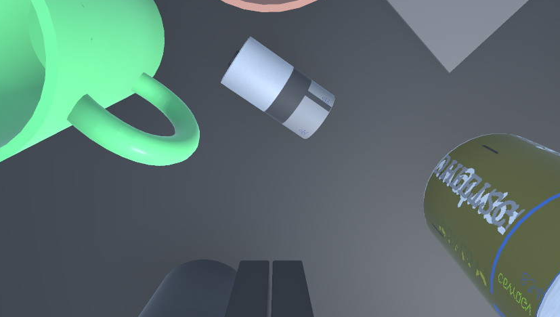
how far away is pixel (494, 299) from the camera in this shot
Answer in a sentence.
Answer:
In camera coordinates, pixel (494, 299) has a depth of 6.4 inches.
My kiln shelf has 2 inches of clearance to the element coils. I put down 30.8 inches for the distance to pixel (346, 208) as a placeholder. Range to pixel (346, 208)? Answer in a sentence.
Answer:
Along the camera's viewing axis, pixel (346, 208) is 9.3 inches out.
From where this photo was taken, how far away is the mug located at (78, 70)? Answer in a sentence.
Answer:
The mug located at (78, 70) has a depth from the camera of 4.4 inches.
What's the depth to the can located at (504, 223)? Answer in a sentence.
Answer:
Seen from the camera, the can located at (504, 223) lies at a depth of 6.3 inches.
